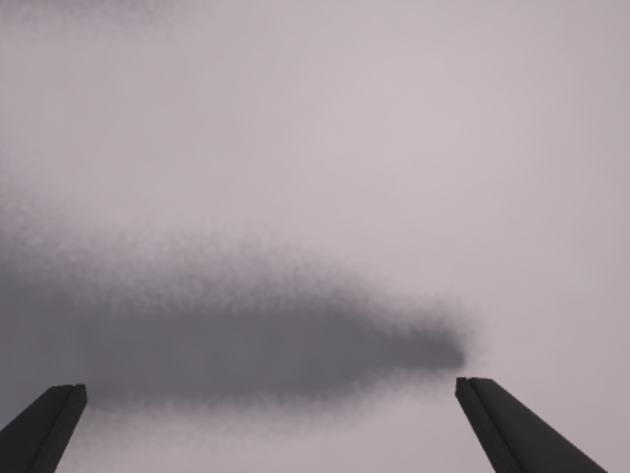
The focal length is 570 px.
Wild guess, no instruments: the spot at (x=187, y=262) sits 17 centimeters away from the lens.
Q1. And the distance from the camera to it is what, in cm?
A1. 12.5 centimeters

